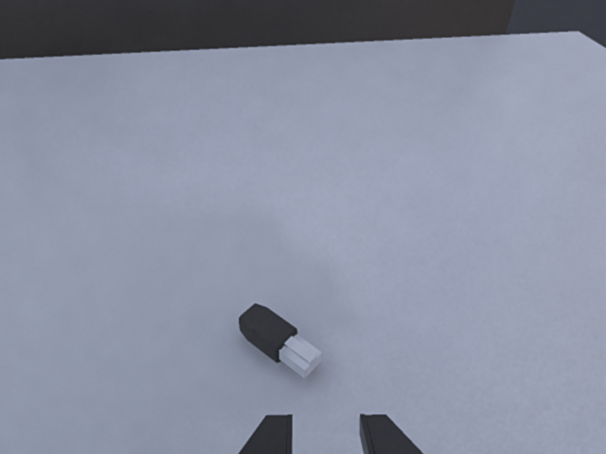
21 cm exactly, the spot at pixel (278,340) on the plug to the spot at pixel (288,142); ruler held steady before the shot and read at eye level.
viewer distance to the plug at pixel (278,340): 23.9 cm.
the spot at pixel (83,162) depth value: 37.6 cm.
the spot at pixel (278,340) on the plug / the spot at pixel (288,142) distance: 21 cm.
